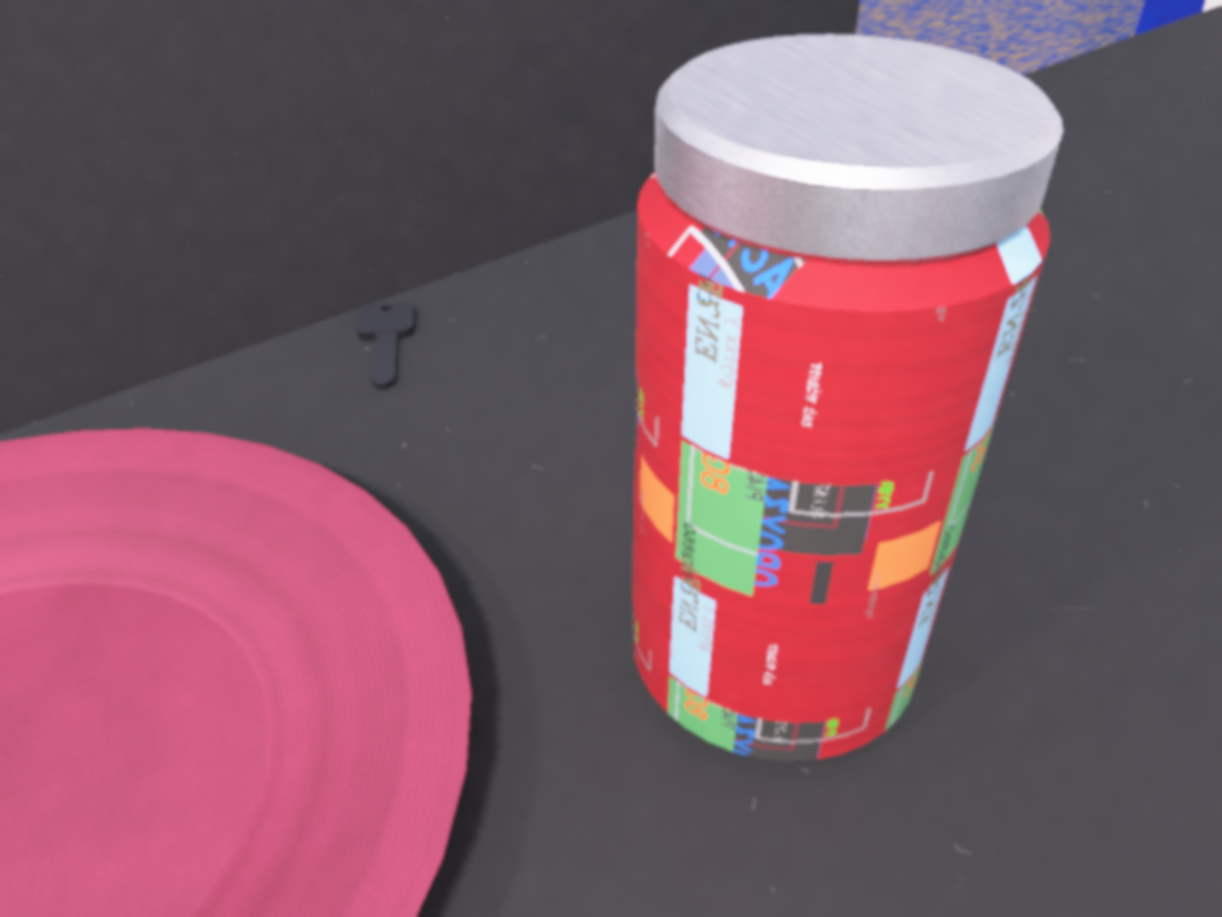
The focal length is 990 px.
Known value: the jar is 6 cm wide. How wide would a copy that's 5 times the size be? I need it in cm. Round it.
30 cm

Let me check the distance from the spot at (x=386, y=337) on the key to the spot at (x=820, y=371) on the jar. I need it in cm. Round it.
22 cm

